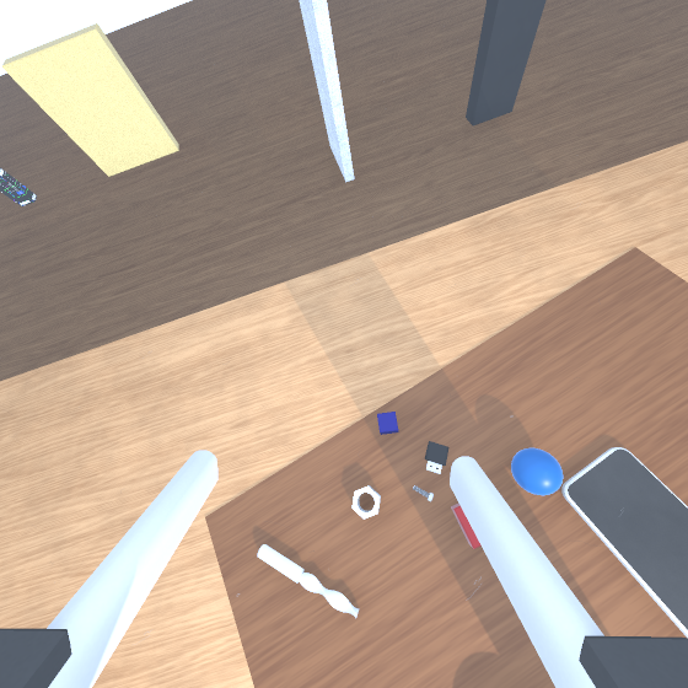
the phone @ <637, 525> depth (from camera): 25 centimetres
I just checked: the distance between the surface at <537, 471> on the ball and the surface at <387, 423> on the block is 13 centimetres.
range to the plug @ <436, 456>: 29 centimetres
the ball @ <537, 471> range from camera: 25 centimetres
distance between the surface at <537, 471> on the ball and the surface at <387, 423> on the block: 13 centimetres
